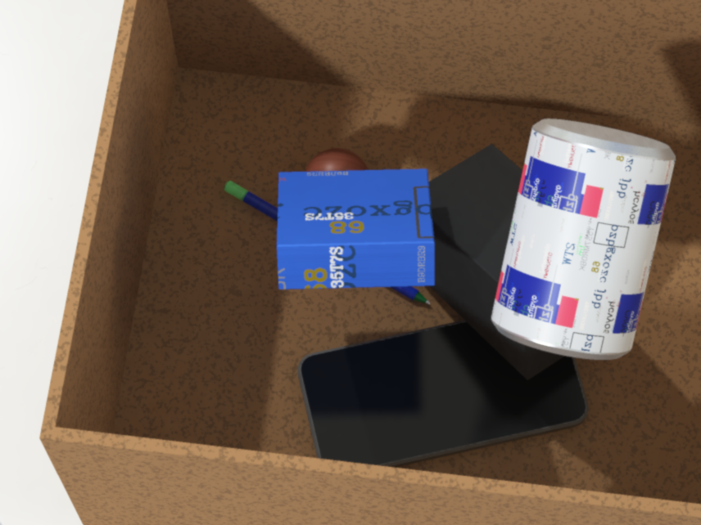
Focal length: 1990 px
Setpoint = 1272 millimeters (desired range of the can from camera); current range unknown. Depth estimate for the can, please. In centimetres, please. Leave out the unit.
98
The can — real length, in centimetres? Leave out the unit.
11.9
